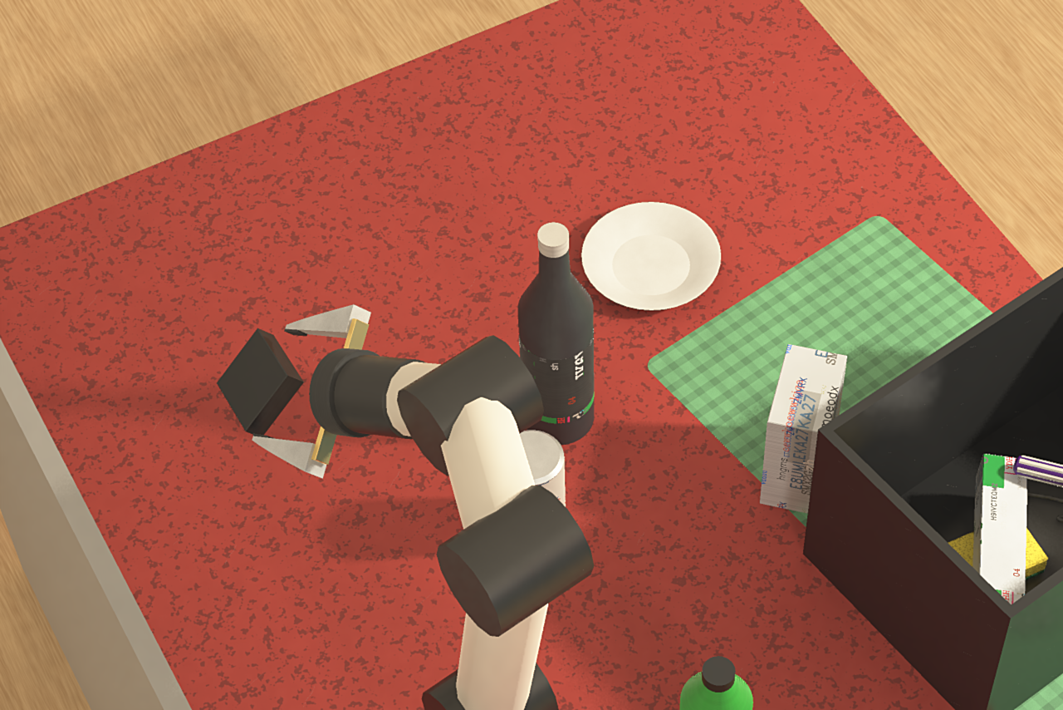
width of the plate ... 0.15 meters
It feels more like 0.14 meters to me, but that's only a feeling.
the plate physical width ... 0.15 meters
